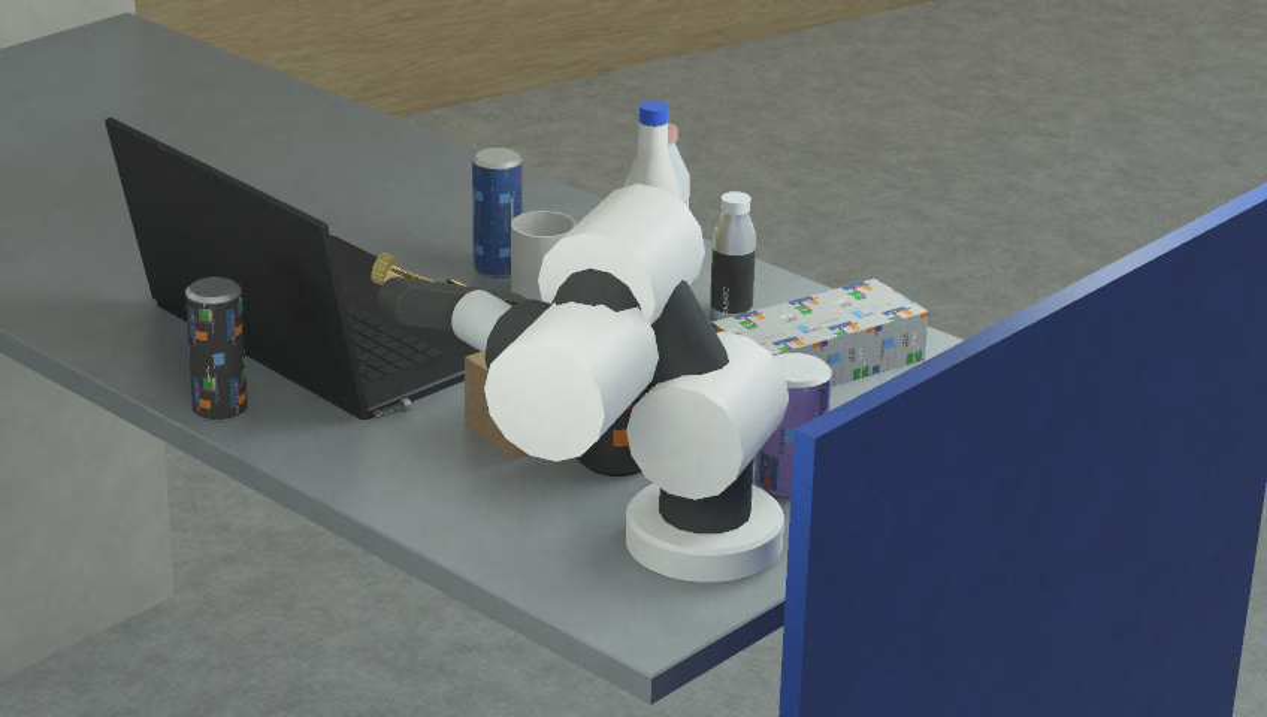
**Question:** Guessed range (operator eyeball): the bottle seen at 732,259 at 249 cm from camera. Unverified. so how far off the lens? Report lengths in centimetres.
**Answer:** 276 cm.

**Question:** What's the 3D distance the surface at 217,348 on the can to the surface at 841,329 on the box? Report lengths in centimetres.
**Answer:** 62 cm.

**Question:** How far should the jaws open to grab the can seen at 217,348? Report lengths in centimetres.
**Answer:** 5 cm.

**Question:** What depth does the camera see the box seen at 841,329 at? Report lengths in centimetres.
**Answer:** 266 cm.

